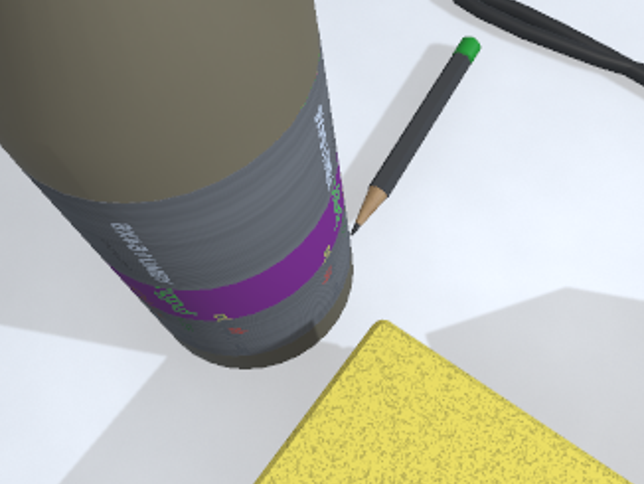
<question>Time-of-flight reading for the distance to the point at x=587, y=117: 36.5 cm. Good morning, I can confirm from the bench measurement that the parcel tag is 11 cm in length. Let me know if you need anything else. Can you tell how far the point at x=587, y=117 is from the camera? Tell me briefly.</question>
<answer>36.5 cm from the camera.</answer>
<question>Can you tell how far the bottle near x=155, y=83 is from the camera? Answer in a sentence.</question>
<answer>The depth is 15.6 cm.</answer>
